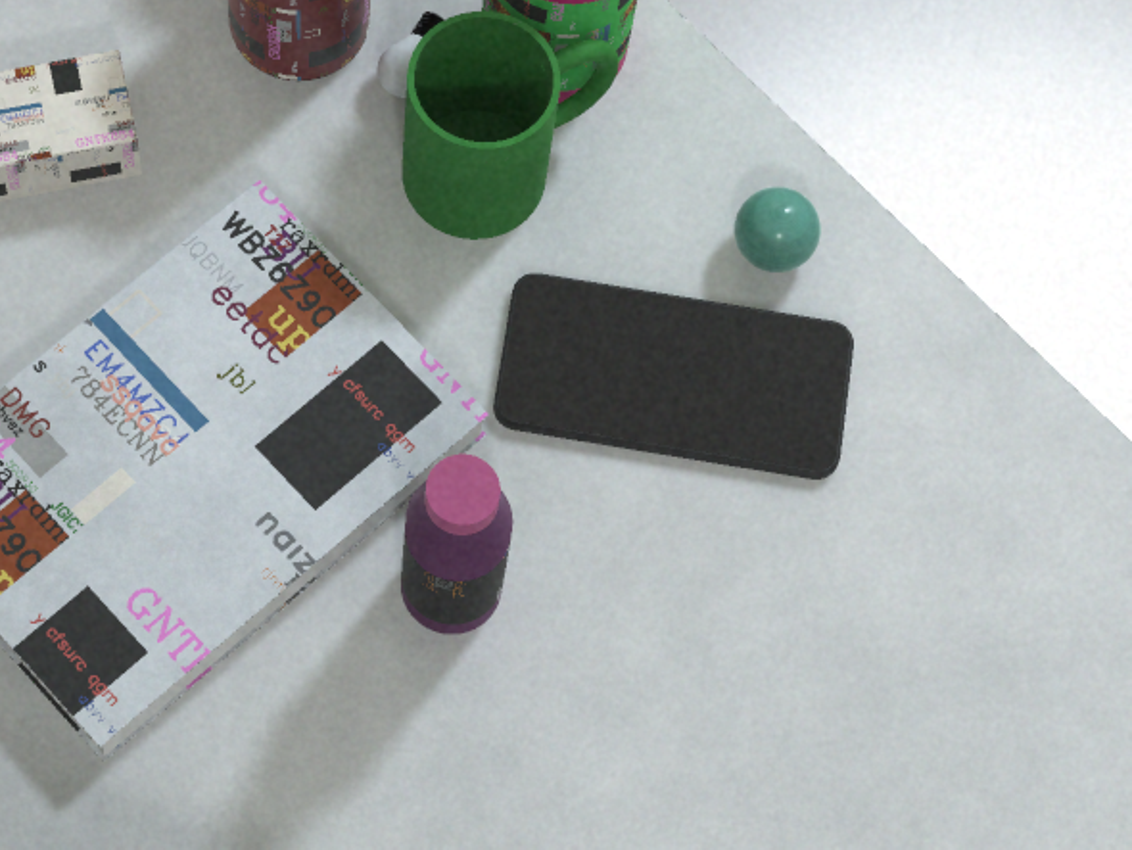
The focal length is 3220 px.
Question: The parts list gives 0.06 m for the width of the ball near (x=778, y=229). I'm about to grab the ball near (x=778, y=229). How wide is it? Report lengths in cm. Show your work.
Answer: Physical size = 6.0 cm (your figure)
There's nothing to calculate: the width is 6.0 cm.
